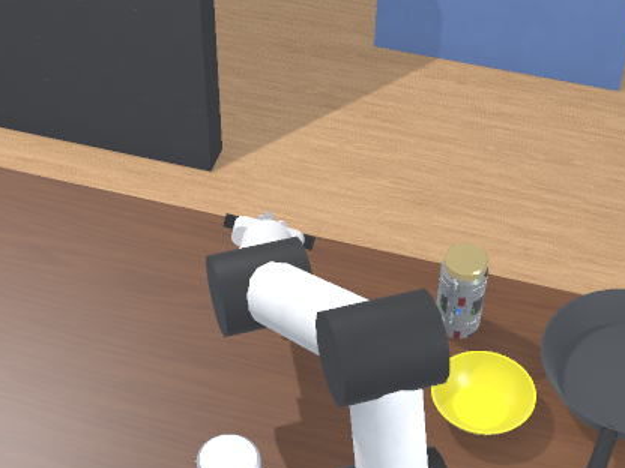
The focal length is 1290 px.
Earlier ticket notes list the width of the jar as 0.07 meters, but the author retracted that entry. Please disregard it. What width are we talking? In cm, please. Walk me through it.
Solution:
Distance ≈ 166.9 cm
Edge pixels: (439, 287), (483, 295)
Apparent size = √((483 - 439)² + (295 - 287)²) = 45 px
True size = distance × apparent size / focal length = 166.9 × 45 / 1290 = 5.8 cm
